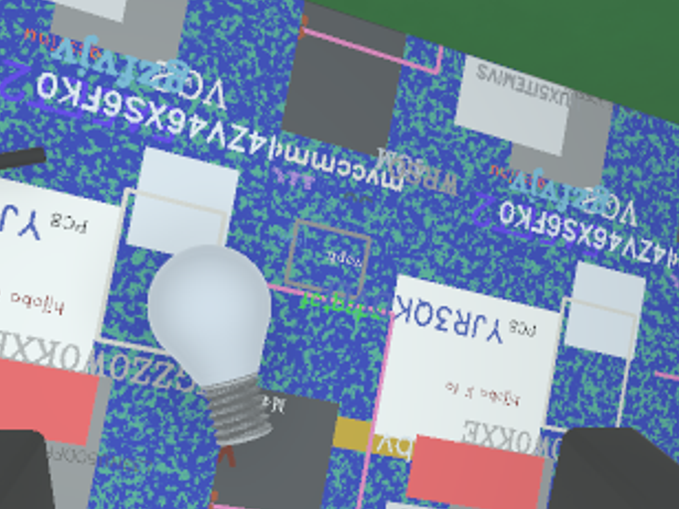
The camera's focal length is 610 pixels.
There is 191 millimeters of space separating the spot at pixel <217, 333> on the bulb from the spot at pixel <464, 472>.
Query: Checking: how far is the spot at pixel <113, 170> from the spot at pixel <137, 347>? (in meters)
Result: It comes to 0.097 meters.
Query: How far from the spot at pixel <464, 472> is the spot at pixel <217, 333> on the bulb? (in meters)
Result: Using the given value, 0.191 meters.
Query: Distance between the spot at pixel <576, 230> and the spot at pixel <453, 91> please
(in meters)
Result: 0.12 meters
